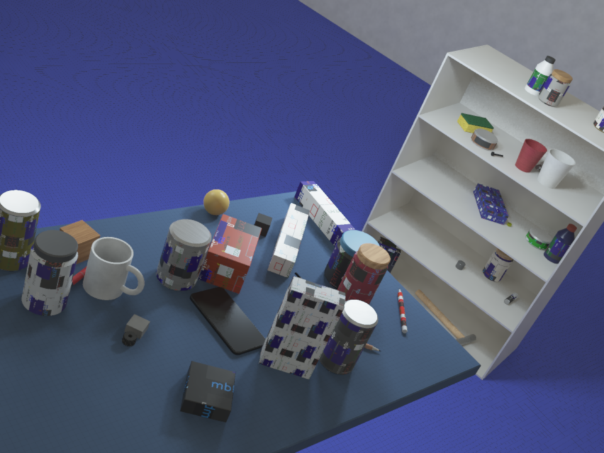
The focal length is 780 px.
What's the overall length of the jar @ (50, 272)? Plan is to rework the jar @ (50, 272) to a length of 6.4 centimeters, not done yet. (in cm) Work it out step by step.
Depth ≈ 120.5 cm
Edges: (41, 315), (58, 230)
Apparent span = √((58 − 41)² + (315 − 230)²) = 87 px
Actual span = depth × apparent span ÷ focal length = 120.5 × 87 ÷ 780 = 13.4 cm
